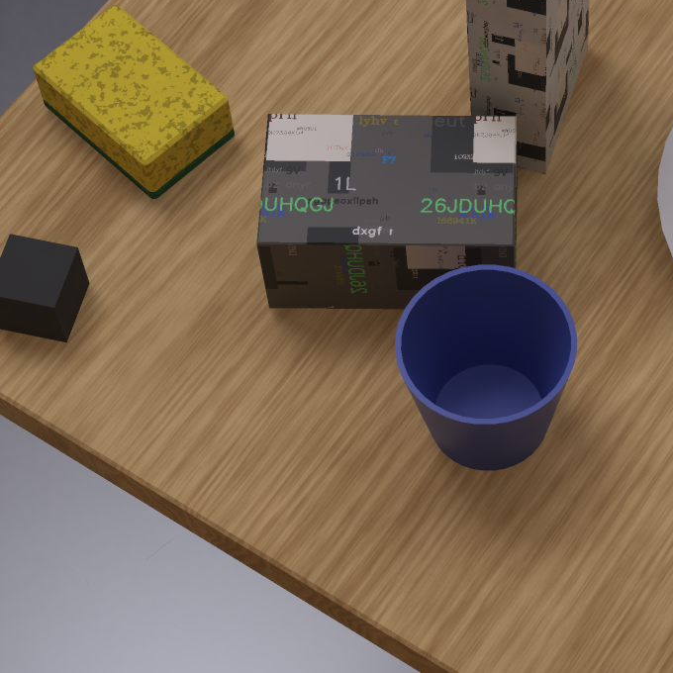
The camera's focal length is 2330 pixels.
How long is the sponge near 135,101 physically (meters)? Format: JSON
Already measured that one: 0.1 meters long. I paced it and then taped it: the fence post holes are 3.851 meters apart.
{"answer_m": 0.1}
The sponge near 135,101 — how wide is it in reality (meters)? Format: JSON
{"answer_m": 0.068}
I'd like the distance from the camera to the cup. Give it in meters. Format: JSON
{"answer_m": 1.211}
